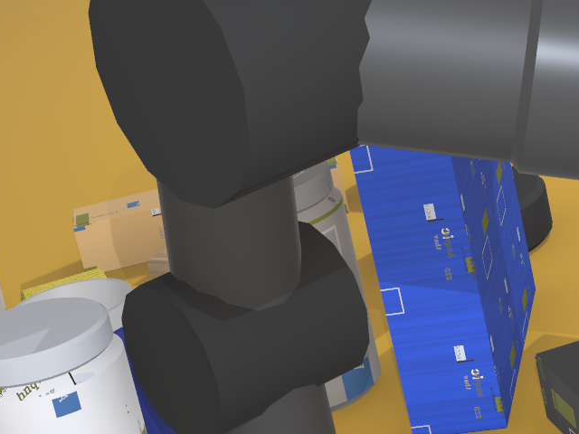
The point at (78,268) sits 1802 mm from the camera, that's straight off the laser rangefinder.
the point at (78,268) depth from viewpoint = 1802 mm
